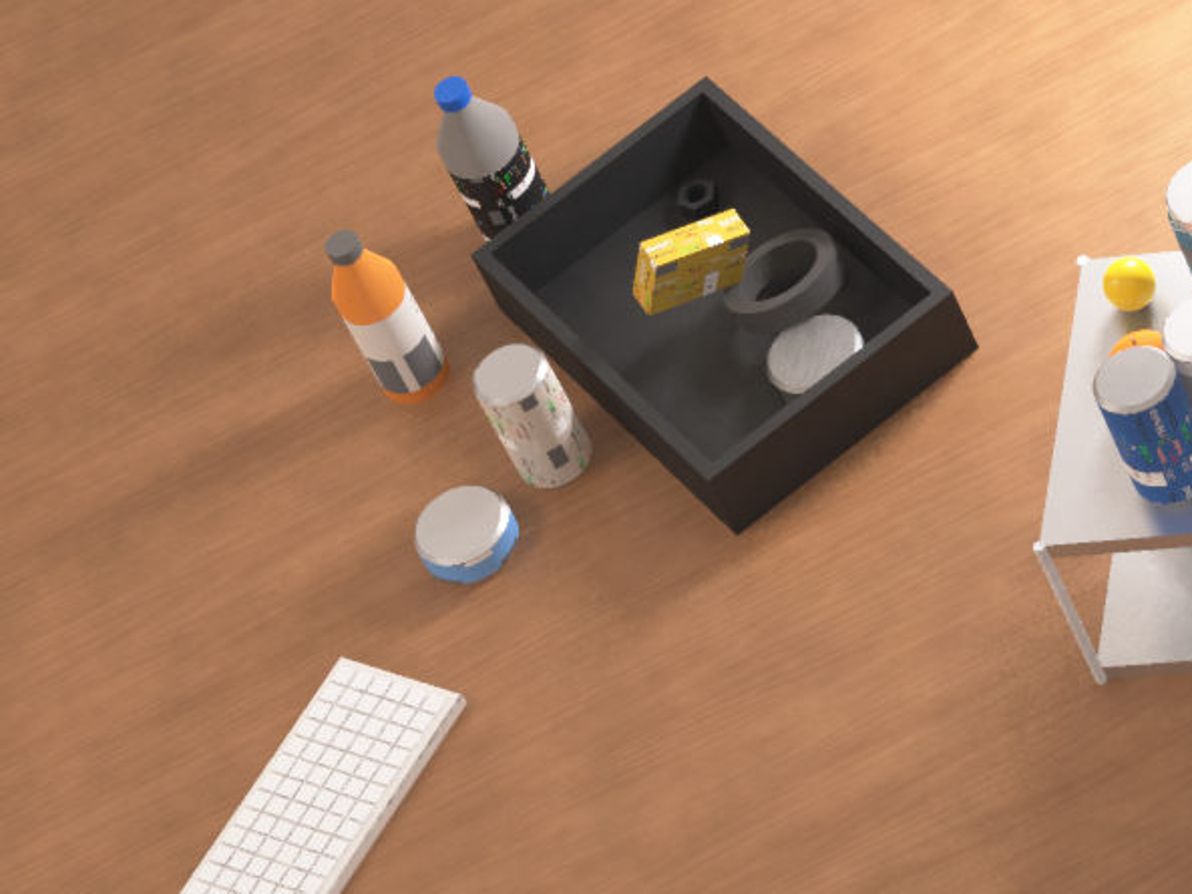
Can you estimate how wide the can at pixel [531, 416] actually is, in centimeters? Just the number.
6
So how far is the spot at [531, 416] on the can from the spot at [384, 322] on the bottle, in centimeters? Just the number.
19
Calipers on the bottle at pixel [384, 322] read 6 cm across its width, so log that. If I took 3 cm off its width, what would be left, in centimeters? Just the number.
3
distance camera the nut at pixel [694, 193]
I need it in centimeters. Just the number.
591
